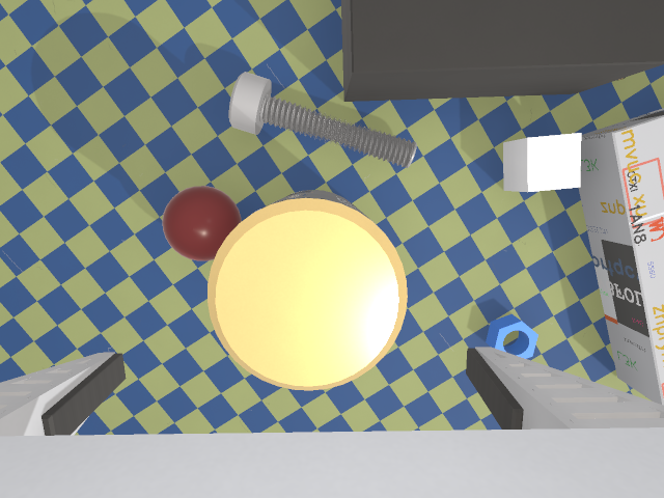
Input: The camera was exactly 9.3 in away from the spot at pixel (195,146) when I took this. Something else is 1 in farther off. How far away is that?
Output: 10.3 in
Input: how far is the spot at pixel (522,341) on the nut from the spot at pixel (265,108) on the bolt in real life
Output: Approximately 8.5 in
